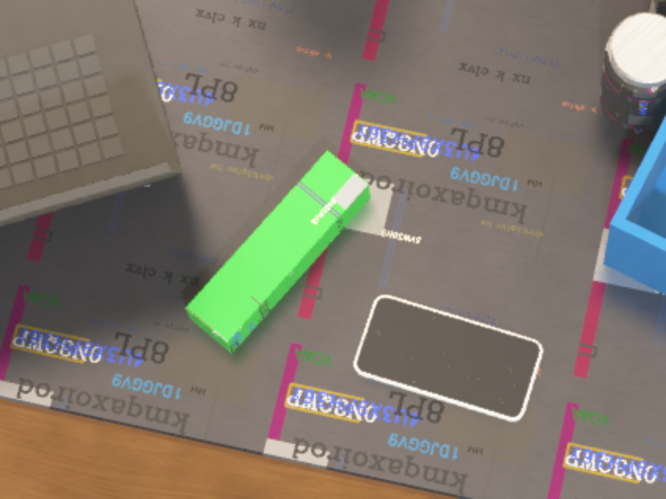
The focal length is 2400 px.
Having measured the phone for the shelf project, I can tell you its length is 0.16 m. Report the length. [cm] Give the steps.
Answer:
Real size = 16.0 cm (your figure)
No estimate is needed, so the answer is 16.0 cm.
